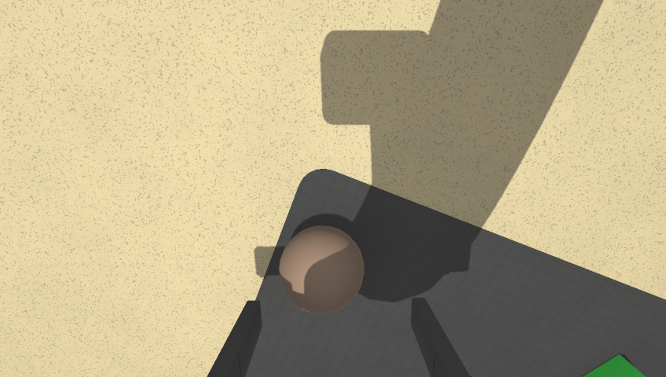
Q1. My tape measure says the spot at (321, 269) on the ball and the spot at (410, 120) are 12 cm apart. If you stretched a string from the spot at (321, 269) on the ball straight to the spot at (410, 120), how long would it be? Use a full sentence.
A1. The distance from the spot at (321, 269) on the ball to the spot at (410, 120) is 12 cm.

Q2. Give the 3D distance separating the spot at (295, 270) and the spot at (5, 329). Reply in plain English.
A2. Straight-line distance, the spot at (295, 270) to the spot at (5, 329): 28.3 cm.

